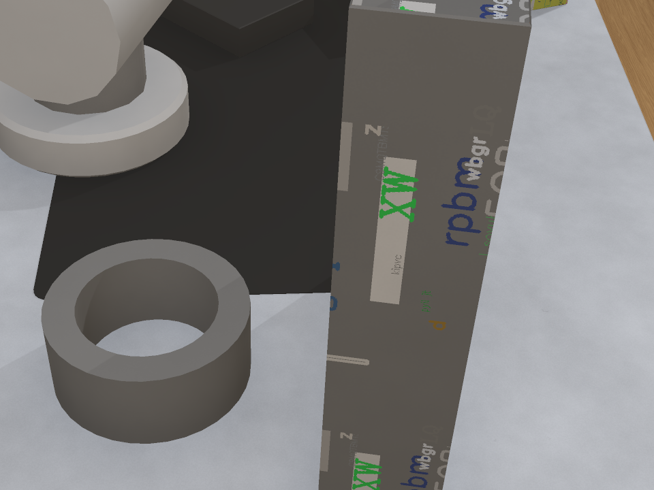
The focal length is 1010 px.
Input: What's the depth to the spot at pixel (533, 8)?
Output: 93 centimetres
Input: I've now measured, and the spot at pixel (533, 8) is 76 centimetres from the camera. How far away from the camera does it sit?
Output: 76 centimetres
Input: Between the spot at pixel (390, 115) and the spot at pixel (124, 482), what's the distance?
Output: 22 centimetres
